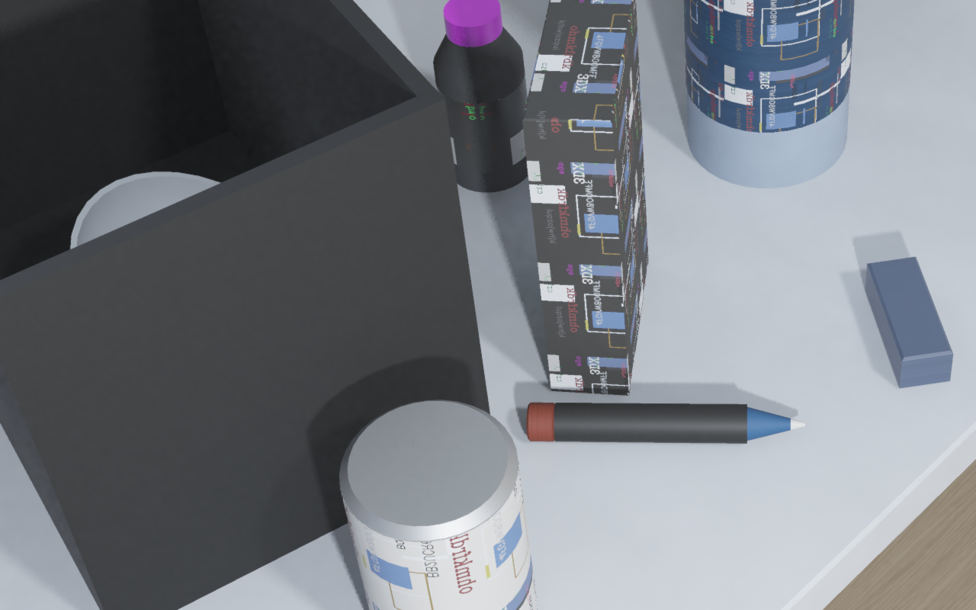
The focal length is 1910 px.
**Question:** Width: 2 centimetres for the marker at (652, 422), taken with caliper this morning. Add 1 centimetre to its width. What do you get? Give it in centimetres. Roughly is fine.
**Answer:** 3 centimetres

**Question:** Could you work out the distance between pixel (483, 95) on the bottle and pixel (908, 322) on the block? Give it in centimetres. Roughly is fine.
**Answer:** 27 centimetres

